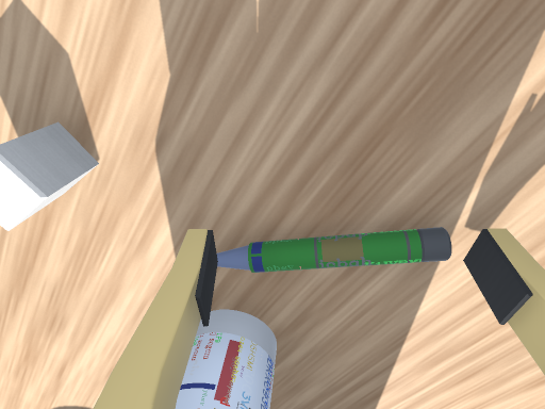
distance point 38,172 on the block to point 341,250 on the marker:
12 centimetres
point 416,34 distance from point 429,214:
7 centimetres
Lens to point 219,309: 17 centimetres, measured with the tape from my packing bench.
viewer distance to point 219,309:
17 centimetres
